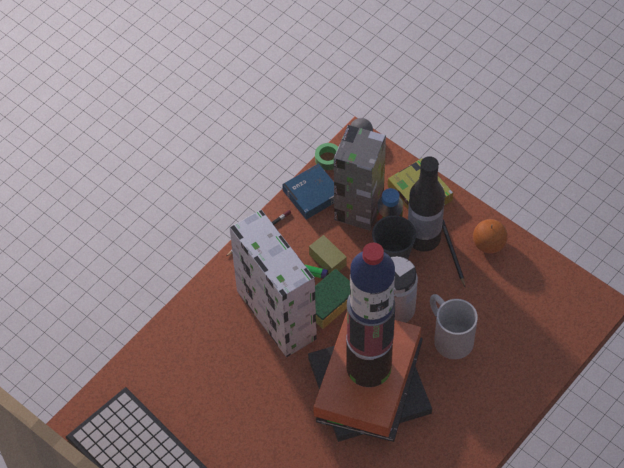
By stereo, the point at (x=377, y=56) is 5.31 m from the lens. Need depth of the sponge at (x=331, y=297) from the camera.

Approx. 3.63 m.

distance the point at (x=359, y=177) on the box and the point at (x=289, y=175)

Approx. 1.49 m.

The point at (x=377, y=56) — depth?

5.31 m.

